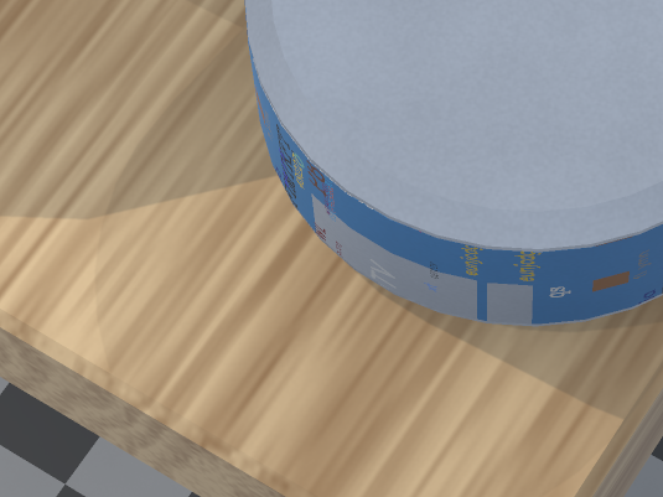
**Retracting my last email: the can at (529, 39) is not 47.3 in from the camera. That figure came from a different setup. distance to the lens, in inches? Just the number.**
16.8

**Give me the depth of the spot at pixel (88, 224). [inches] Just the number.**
17.9

